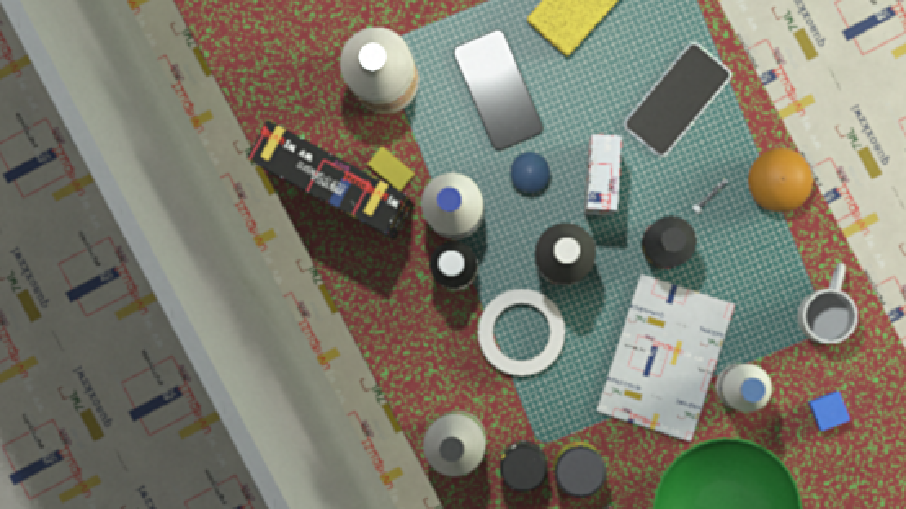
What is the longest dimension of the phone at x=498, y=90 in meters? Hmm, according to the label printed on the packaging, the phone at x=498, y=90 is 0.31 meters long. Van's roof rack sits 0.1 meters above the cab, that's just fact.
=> 0.31 meters.
